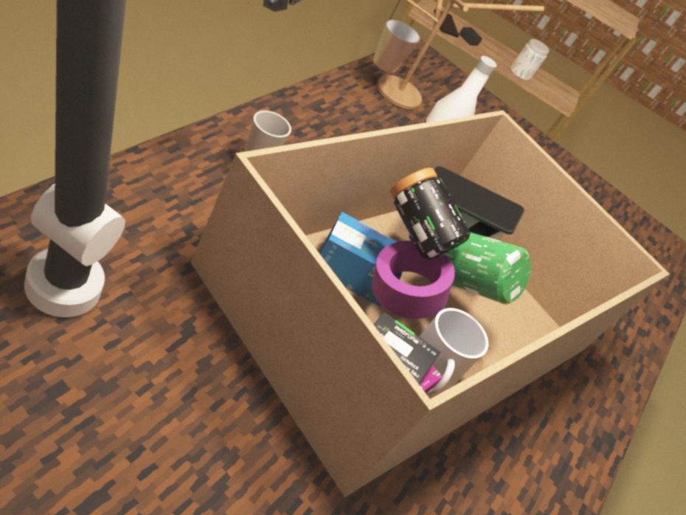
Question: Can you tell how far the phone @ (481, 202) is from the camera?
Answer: 114 centimetres

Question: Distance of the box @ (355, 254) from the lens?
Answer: 109 centimetres

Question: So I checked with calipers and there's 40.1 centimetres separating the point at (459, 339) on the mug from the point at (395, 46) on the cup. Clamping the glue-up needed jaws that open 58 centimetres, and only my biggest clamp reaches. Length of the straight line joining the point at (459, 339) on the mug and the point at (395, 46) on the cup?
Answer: 40.1 centimetres

